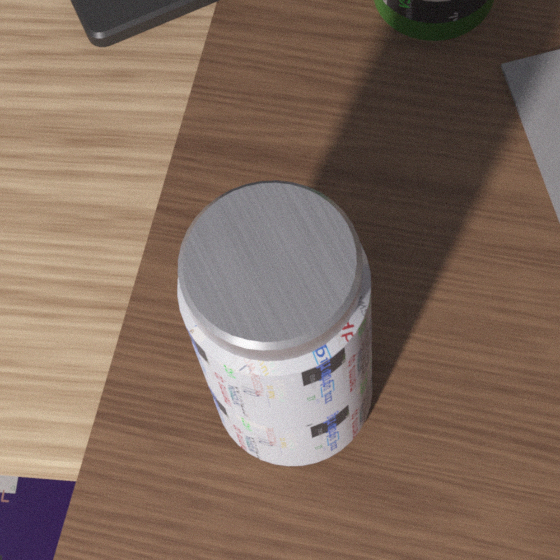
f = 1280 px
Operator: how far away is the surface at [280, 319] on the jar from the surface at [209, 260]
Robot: I'd say 32 mm.
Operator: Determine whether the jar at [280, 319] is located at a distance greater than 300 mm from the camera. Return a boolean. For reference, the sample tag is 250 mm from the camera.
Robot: True
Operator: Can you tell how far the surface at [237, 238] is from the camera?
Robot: It's about 433 mm away.
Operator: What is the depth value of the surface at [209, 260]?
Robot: About 430 mm from the camera.
